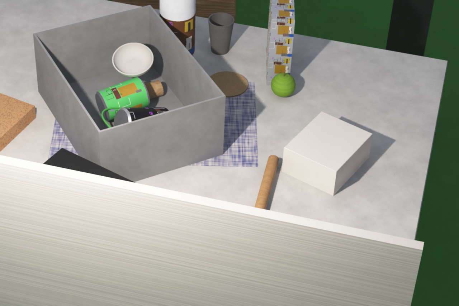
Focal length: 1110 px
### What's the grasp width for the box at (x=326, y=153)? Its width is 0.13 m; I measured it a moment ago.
0.13 m

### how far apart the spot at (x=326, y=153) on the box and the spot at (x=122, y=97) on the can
About 0.39 m

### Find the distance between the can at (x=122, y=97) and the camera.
About 2.04 m

